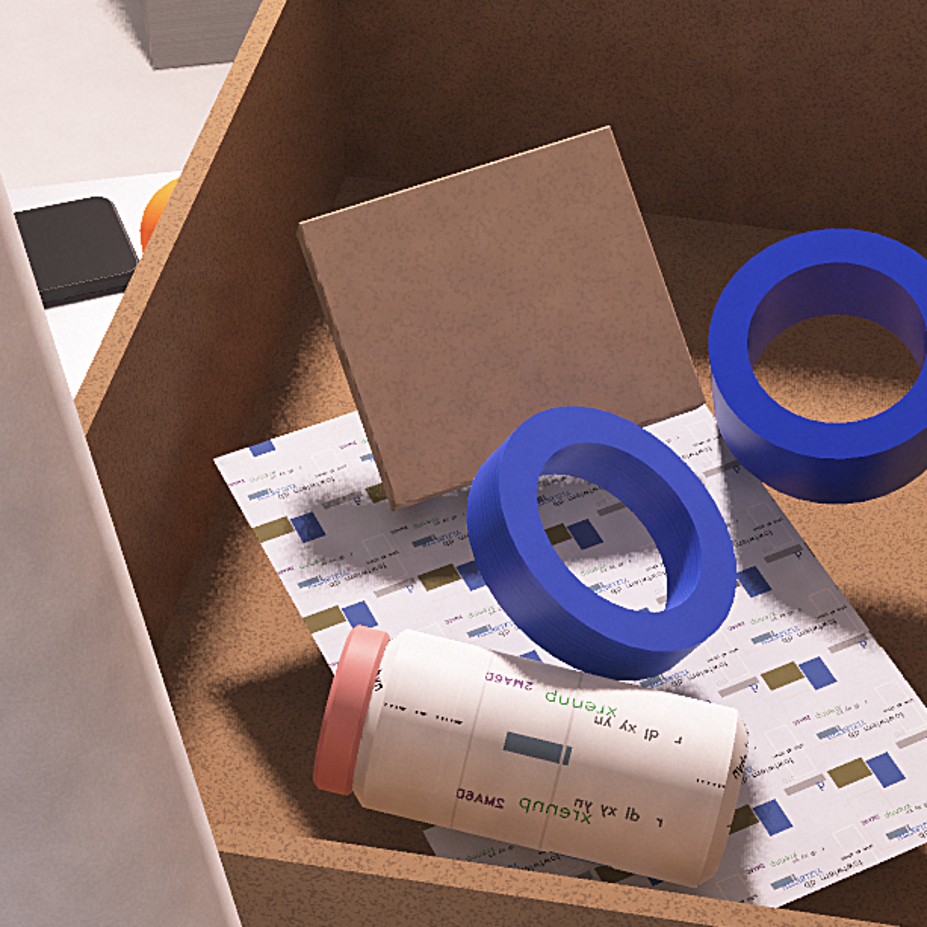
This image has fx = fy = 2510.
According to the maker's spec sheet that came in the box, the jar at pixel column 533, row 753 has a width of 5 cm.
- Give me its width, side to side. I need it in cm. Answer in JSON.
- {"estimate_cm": 5}
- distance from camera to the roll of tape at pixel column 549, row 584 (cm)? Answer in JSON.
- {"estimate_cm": 69.4}
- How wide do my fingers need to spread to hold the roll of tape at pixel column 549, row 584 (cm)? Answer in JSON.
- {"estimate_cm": 8}
